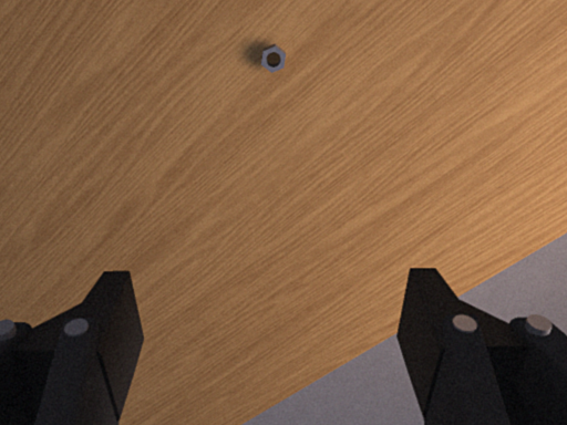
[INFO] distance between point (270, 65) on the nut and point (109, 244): 216 mm
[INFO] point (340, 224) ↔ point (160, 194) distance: 158 mm
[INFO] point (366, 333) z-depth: 500 mm
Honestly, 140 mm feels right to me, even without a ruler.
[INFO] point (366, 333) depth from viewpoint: 500 mm
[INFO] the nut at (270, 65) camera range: 344 mm
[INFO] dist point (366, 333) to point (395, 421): 1875 mm
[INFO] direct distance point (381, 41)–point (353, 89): 38 mm
